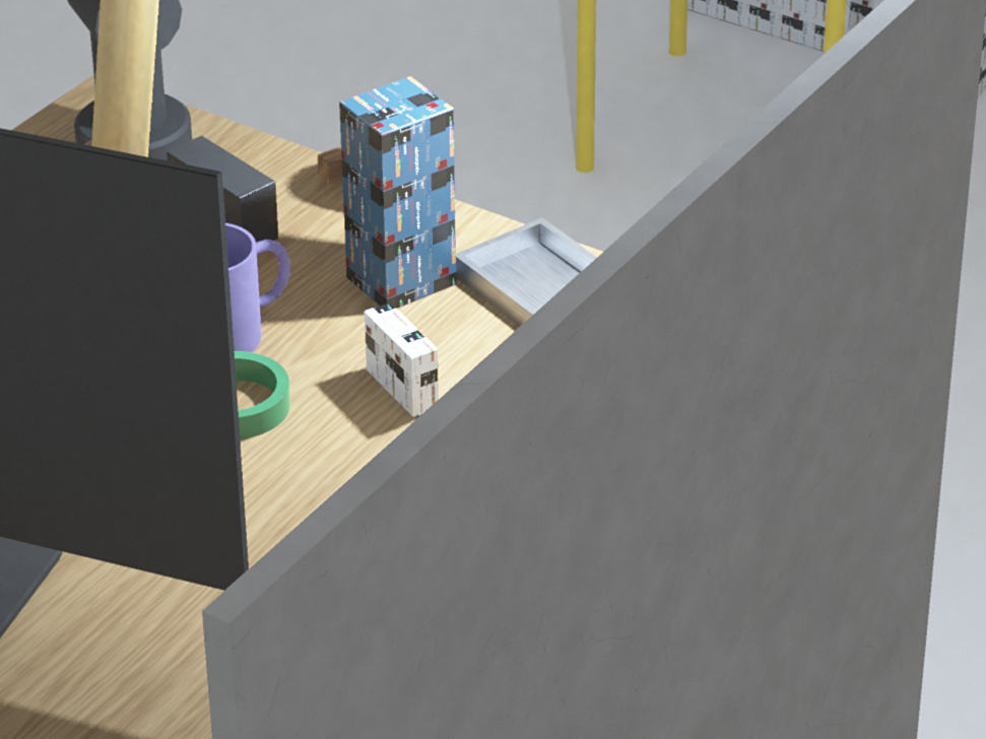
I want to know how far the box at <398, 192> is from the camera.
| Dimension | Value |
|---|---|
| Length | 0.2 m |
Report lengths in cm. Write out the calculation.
Physical size = 20.0 cm (as stated)
Edge pixels: (395, 81), (404, 305)
Apparent size = sqrt((404 - 395)^2 + (305 - 81)^2) = 224 px
Focal length: about 3090 px
Distance = focal length * physical size / apparent size = 3090 * 20.0 / 224 = 275.9 cm
